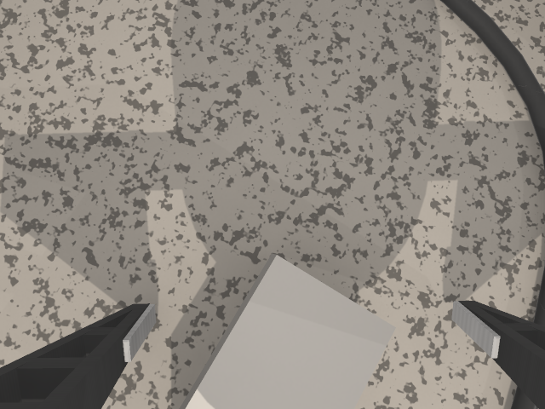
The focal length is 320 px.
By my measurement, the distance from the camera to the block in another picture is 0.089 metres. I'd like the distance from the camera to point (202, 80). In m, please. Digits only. 0.112
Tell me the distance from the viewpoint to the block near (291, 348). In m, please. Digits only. 0.073
